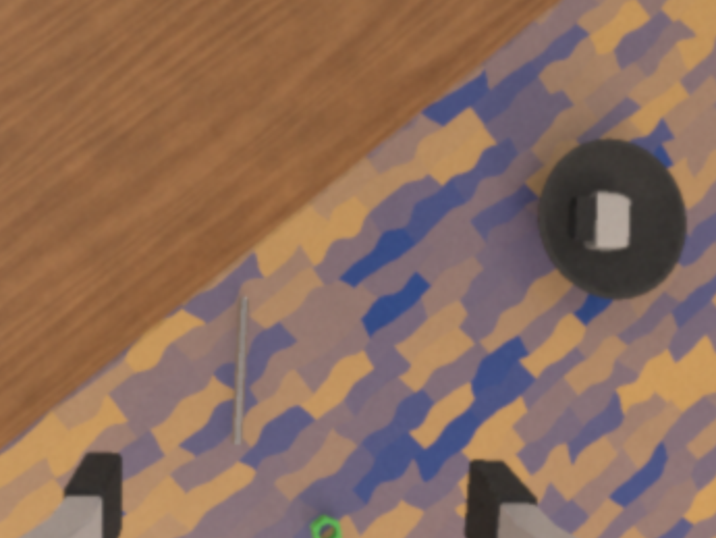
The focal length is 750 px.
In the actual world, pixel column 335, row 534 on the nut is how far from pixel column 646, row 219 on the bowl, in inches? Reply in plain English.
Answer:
It's about 8.9 inches.
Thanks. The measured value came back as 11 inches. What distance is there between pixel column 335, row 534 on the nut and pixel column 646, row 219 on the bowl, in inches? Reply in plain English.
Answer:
I get 11 inches.
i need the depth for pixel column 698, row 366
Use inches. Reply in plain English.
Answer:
That's 20.4 inches.
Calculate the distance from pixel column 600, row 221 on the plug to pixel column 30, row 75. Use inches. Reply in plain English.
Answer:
It comes to 41.7 inches.
